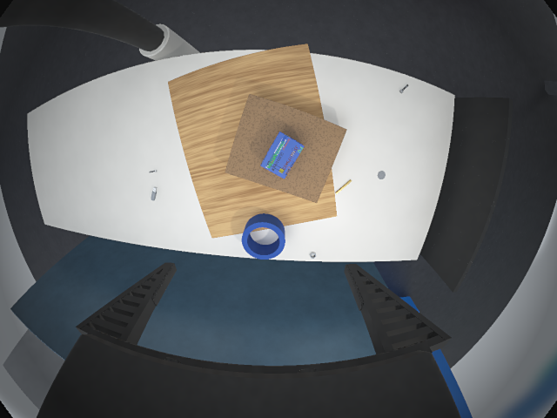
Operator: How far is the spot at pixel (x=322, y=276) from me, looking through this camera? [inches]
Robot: 32.1 inches
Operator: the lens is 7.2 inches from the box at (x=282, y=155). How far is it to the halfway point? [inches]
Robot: 3.6 inches
